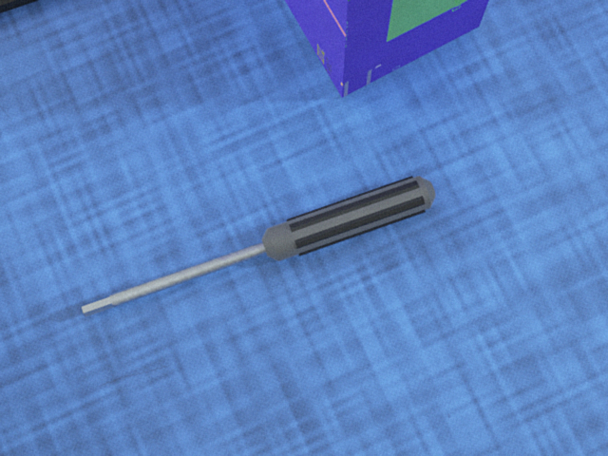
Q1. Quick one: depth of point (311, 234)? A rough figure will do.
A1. 0.31 m.

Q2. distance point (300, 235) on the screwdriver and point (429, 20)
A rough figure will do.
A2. 0.08 m.

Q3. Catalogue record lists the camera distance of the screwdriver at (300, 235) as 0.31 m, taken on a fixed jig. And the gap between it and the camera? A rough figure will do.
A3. 0.31 m.

